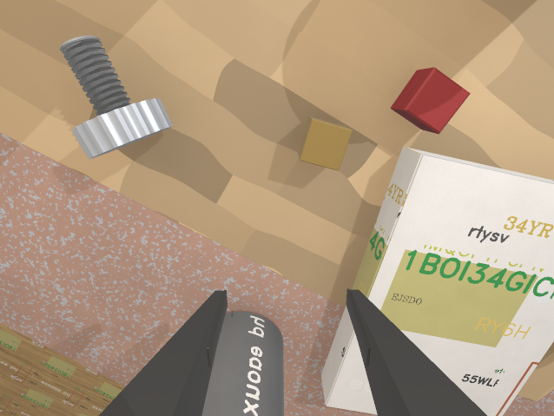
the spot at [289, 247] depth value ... 22.2 cm
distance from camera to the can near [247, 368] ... 18.8 cm
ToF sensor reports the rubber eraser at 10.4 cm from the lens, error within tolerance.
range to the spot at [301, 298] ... 23.8 cm
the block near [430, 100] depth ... 16.2 cm
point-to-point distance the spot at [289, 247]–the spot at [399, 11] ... 15.8 cm
